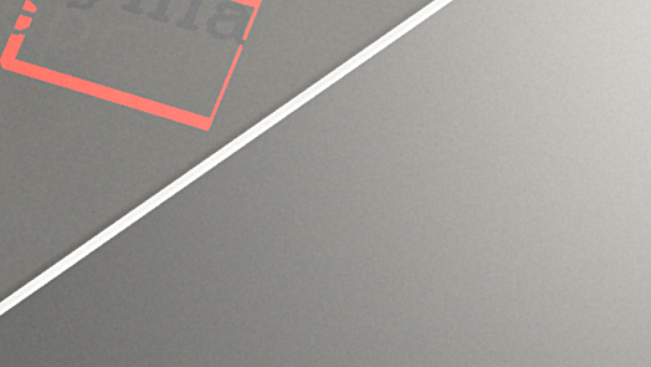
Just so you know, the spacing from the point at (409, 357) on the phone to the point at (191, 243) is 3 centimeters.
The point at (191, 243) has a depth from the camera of 43 centimeters.
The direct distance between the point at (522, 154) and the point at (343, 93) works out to 2 centimeters.
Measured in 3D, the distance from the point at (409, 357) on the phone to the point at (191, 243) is 3 centimeters.
